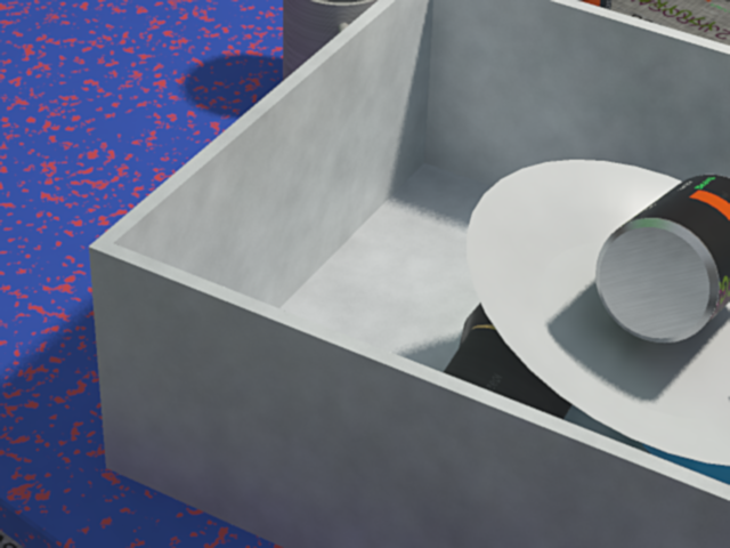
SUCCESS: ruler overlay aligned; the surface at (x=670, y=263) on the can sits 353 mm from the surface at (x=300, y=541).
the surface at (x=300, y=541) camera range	1448 mm
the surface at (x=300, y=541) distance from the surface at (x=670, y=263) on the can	353 mm
